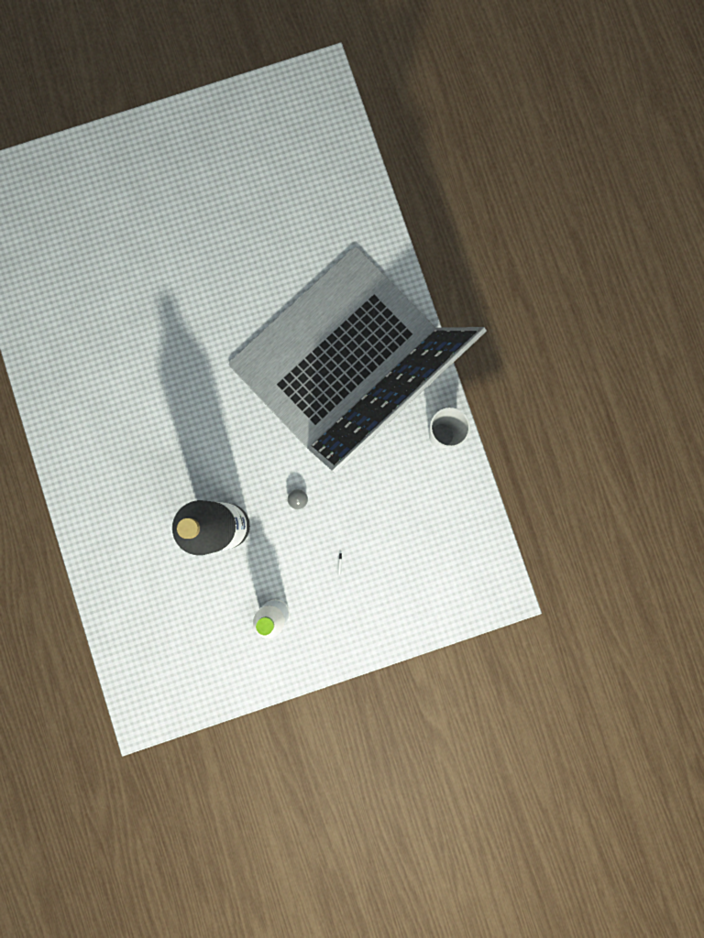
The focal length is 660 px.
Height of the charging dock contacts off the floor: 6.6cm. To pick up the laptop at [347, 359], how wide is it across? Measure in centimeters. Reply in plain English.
Around 34.5cm, I'd say.
